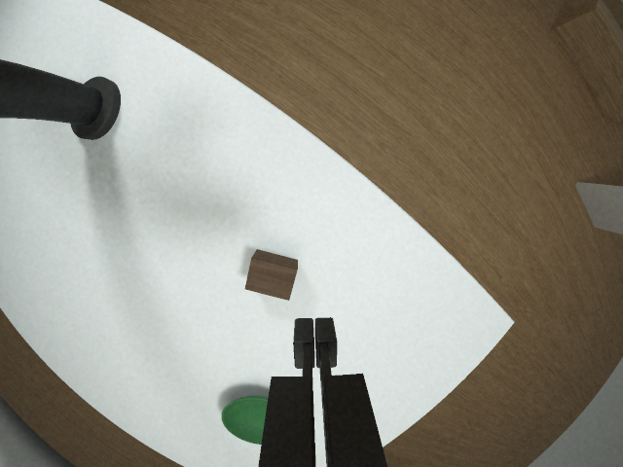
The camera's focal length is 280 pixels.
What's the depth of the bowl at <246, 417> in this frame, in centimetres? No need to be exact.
38
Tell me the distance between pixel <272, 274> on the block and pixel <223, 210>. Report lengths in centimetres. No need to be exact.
10
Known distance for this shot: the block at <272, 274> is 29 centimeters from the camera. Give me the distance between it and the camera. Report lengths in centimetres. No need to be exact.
29
